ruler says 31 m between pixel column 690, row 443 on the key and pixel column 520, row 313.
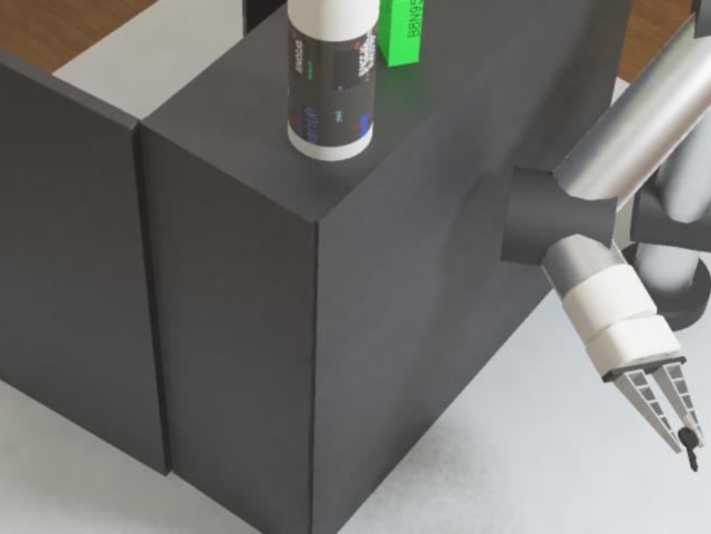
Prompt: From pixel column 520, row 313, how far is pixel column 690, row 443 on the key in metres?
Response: 31 m can't be right. It looks like about 0.45 m.

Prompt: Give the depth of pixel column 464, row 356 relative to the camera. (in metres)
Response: 1.73 m

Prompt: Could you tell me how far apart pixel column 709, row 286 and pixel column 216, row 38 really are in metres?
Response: 0.72 m

